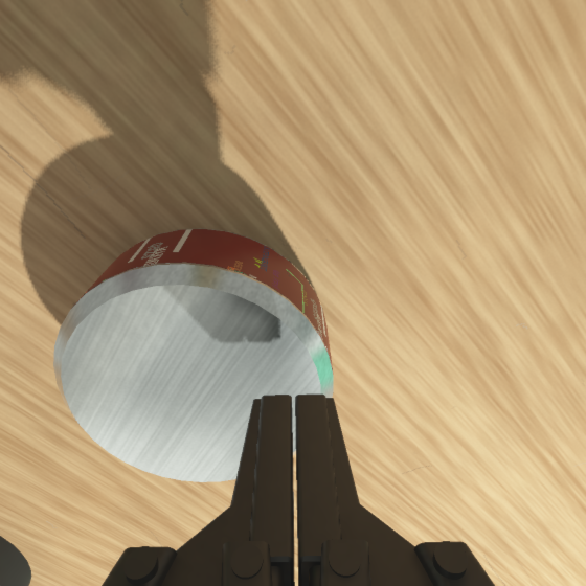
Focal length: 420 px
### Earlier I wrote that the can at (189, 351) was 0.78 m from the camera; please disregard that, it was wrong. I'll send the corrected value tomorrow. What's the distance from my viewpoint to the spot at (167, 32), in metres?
0.111m

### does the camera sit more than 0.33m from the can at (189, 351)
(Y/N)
N

